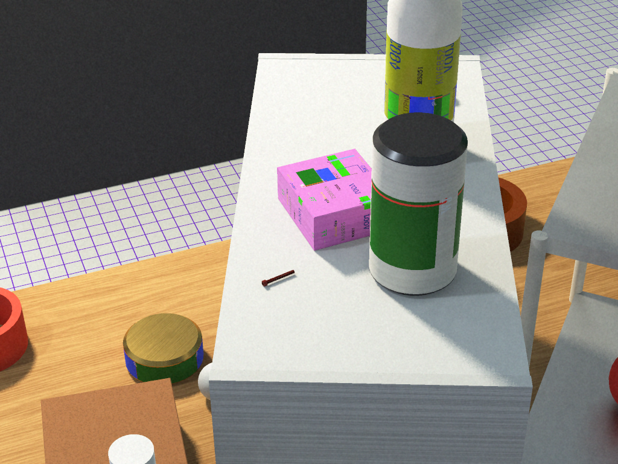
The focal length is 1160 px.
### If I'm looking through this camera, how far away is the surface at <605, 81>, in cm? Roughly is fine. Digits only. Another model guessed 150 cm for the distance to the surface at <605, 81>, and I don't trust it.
117

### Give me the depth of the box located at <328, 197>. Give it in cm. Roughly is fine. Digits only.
90

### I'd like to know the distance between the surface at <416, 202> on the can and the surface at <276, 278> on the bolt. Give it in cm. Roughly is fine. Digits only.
13

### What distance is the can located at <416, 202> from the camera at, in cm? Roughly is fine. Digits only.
80

